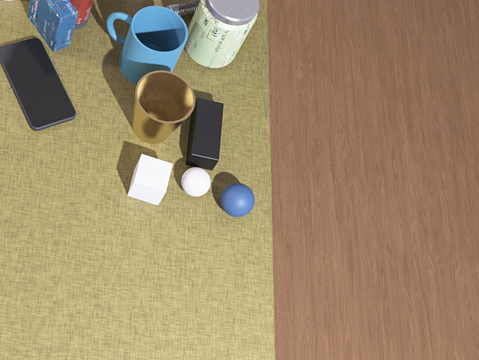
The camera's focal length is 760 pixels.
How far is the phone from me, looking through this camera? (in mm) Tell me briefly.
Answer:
Looks like 1079 mm.
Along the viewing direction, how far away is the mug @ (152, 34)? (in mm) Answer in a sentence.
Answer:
It's 1138 mm away.
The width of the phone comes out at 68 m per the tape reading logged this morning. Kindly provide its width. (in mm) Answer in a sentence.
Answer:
It looks closer to 68 mm, so I'd double-check that 68 m.
